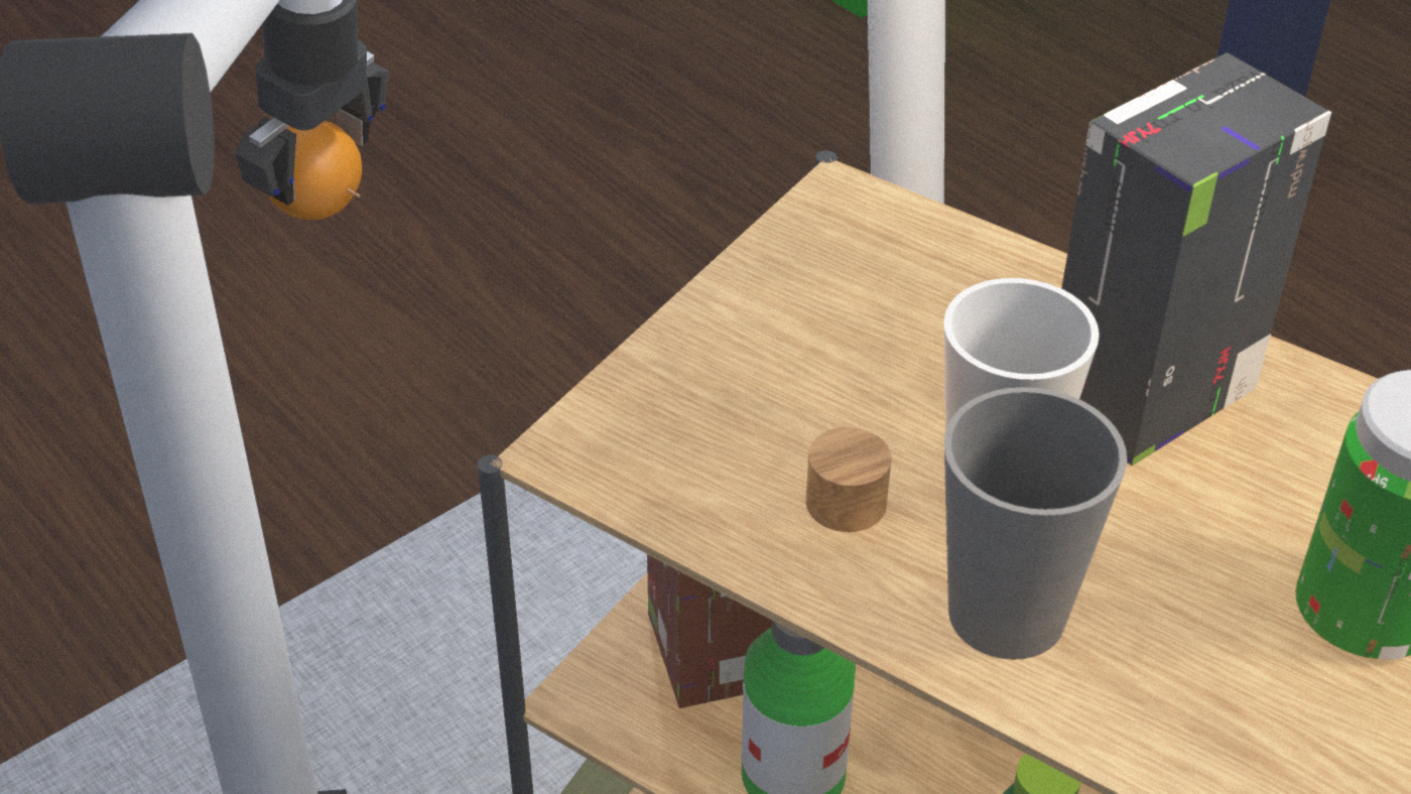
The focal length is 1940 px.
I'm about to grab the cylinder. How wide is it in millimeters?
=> 37 mm.
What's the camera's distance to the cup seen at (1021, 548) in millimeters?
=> 787 mm.
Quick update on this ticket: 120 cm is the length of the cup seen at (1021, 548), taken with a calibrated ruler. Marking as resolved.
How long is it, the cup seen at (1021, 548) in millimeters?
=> 120 cm can't be right. It looks like about 118 mm.
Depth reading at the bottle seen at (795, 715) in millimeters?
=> 958 mm.
